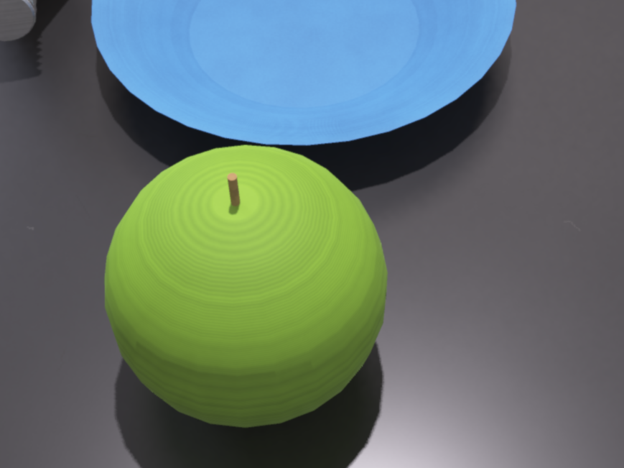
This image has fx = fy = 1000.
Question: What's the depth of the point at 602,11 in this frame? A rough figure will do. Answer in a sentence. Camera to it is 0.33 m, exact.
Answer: The point at 602,11 sits 0.33 m from the camera.

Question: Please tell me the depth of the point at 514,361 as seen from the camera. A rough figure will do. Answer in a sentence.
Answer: The point at 514,361 sits 0.25 m from the camera.

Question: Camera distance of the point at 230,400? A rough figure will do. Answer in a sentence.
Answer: The scene depth at the point at 230,400 is 0.21 m.

